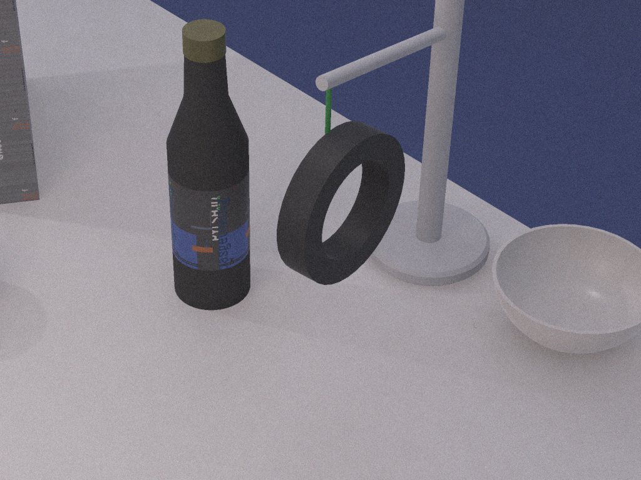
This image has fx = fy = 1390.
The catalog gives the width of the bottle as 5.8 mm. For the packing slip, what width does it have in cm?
5.8 mm can't be right. It looks like about 5.8 cm.

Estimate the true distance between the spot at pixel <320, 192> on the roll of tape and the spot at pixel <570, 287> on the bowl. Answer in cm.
~27.8 cm

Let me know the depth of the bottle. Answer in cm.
~99.5 cm

